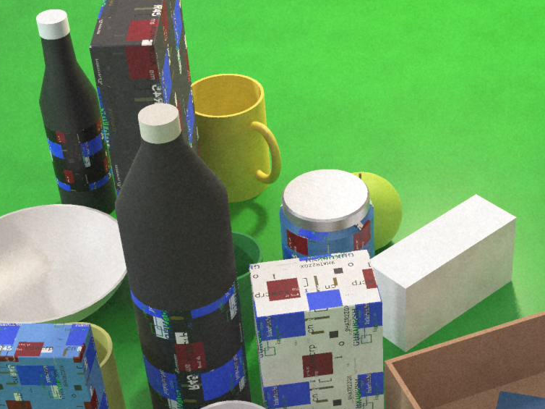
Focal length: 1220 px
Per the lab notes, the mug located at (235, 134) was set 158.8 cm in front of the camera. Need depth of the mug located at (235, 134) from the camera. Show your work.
Depth = 158.8 cm (given)
So the depth is 158.8 cm.
